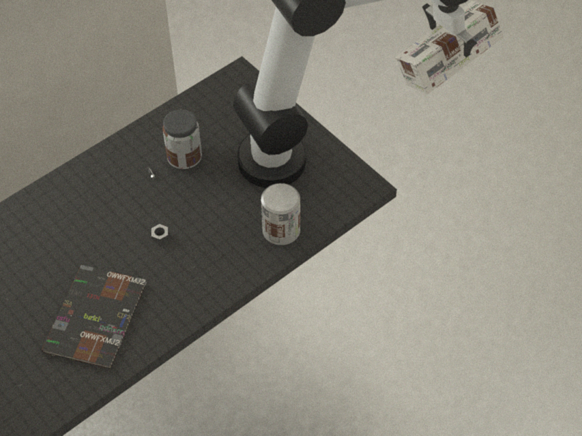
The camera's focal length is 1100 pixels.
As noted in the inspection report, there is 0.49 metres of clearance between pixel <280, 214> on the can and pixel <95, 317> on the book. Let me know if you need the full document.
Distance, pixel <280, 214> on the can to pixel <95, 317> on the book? 0.49 metres
